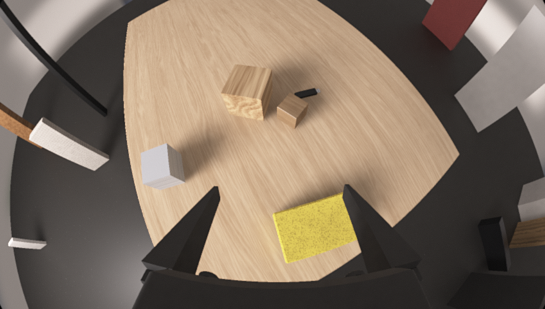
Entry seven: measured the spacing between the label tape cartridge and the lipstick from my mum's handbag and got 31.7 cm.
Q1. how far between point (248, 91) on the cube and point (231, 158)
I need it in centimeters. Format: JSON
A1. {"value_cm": 9.6}

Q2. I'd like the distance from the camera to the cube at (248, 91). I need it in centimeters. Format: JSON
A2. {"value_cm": 24.5}

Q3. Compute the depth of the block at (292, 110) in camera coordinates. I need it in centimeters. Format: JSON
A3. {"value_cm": 26.1}

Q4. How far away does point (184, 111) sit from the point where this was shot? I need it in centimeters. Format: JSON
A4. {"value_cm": 30.5}

